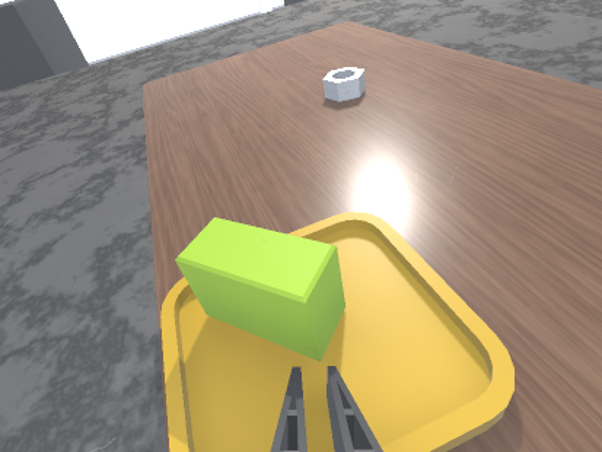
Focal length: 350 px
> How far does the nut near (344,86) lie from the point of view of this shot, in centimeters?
That's 35.5 cm.
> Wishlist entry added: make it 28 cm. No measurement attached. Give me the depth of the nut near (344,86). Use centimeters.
35.5 cm, roughly.
